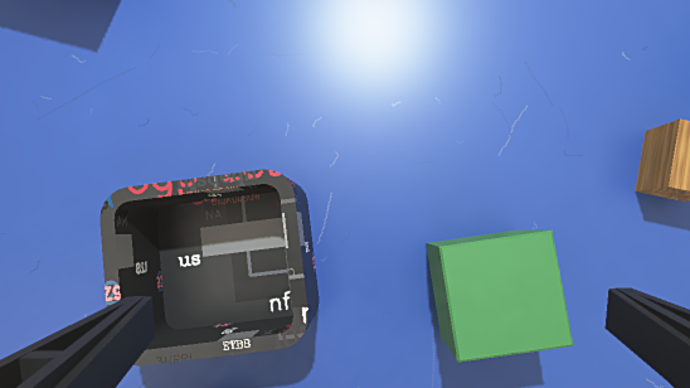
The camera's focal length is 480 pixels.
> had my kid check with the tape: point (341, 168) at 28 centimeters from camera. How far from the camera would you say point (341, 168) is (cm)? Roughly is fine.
28 centimeters
